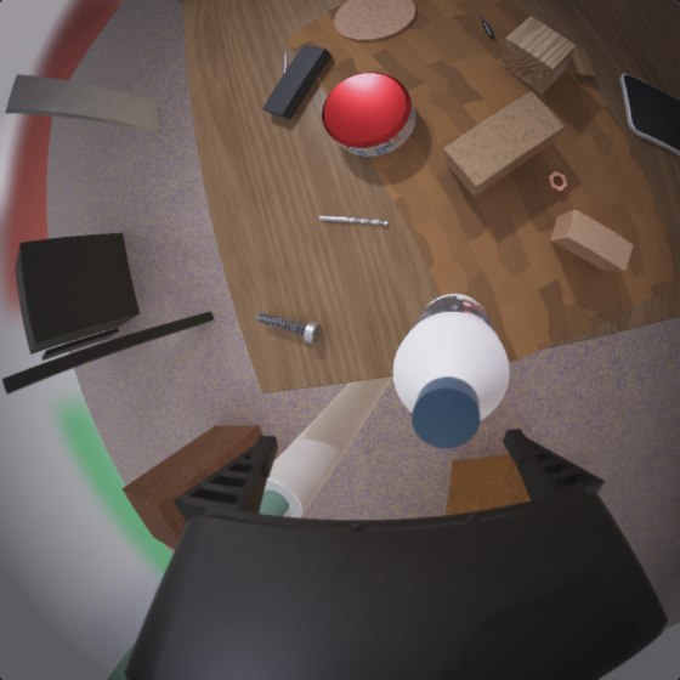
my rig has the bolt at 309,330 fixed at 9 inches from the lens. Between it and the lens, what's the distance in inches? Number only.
9

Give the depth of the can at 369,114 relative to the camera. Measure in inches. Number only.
6

